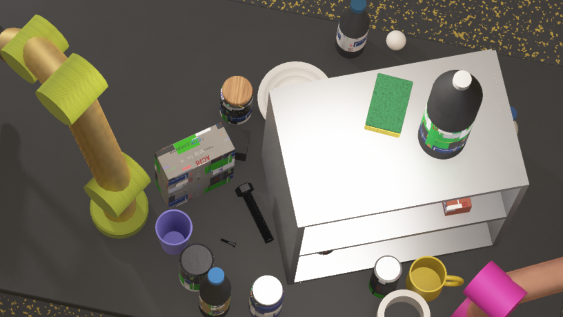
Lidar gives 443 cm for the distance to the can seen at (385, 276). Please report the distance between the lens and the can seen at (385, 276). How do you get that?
Distance from the camera = 443.0 cm (from the question)
Answer: 443.0 cm
